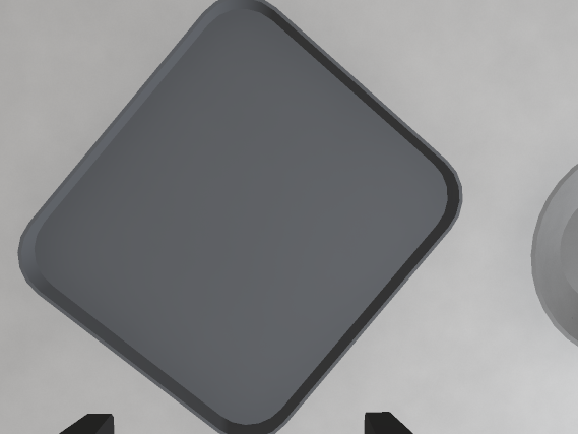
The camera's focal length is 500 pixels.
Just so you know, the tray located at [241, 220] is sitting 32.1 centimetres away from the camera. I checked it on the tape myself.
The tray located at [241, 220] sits 32.1 centimetres from the camera.
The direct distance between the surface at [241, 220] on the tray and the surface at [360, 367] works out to 12.8 centimetres.
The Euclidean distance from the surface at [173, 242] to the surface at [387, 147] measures 15.2 centimetres.
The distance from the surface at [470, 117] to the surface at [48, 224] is 28.1 centimetres.
